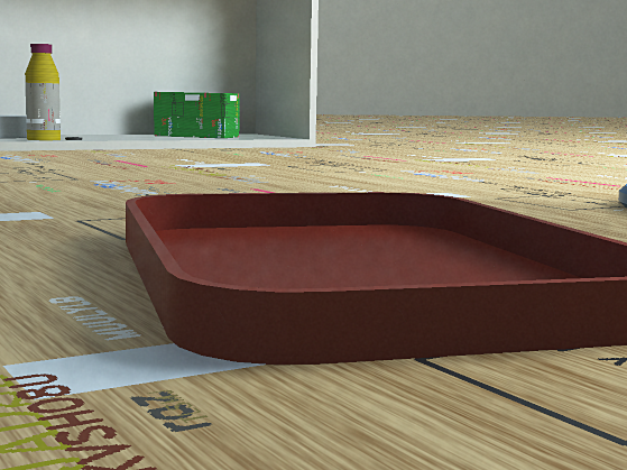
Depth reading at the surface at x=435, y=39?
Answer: approximately 438.2 cm
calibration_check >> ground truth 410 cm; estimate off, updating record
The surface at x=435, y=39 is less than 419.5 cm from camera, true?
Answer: yes
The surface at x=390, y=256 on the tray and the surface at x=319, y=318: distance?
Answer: approximately 18.7 cm
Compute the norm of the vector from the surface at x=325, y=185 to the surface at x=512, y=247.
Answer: approximately 38.3 cm
